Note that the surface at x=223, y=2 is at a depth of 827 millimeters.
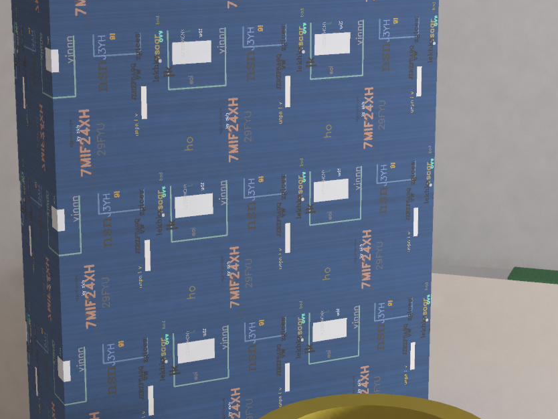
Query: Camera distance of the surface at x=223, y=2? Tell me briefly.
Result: Using the given value, 827 millimeters.
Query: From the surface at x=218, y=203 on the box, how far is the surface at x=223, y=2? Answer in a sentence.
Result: I get 117 millimeters.
